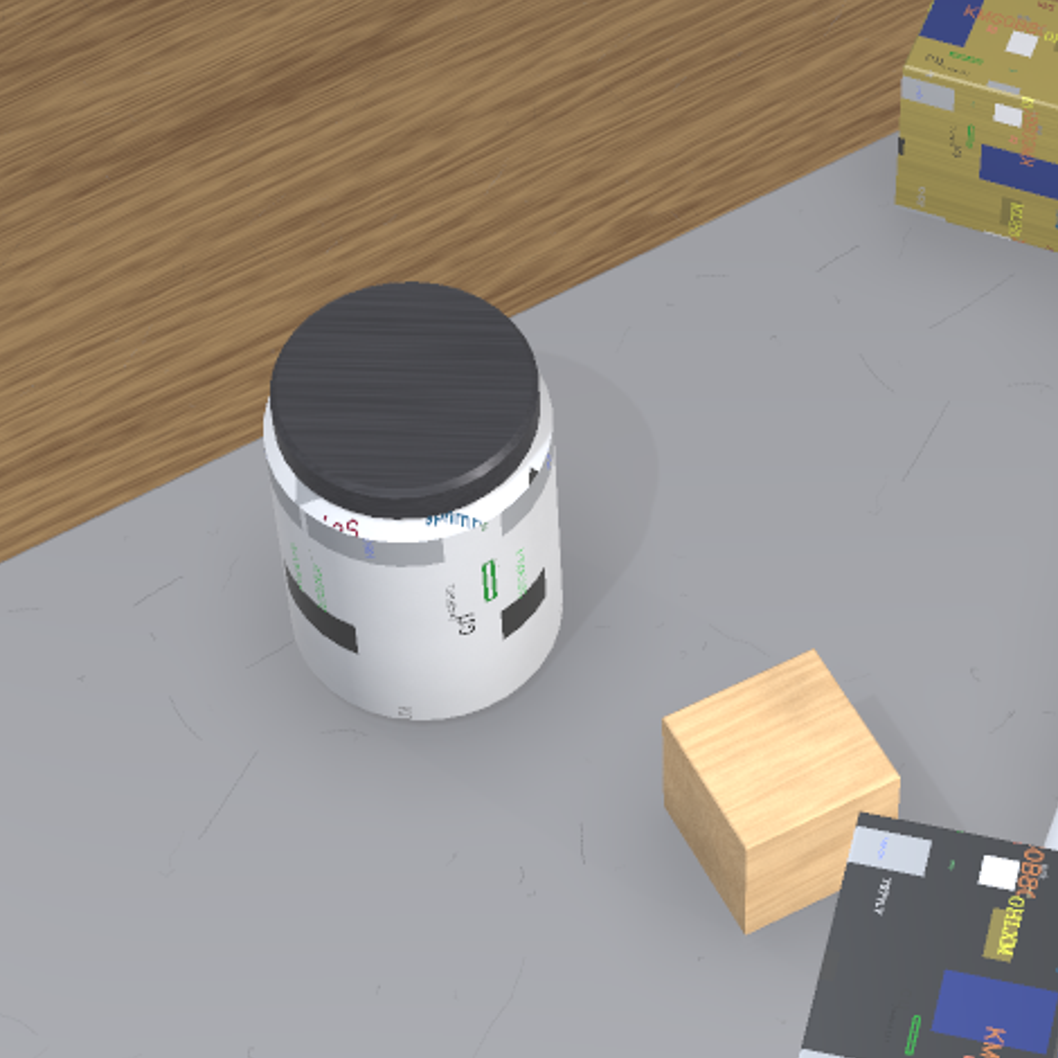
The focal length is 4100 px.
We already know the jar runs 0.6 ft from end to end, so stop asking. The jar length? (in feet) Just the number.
0.6
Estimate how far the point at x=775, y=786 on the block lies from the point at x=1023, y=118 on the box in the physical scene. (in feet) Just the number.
1.1
